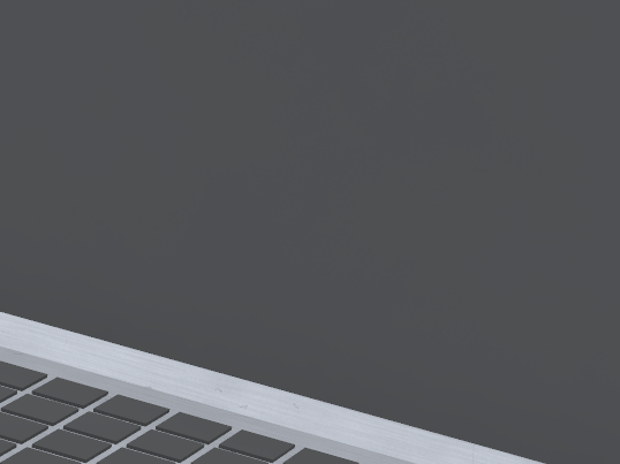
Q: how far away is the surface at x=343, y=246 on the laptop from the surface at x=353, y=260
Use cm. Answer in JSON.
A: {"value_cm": 0.5}
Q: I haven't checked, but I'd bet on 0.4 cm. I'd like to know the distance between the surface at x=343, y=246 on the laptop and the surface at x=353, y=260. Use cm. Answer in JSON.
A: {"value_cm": 0.5}
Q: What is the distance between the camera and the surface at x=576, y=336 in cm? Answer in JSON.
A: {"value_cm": 95.6}
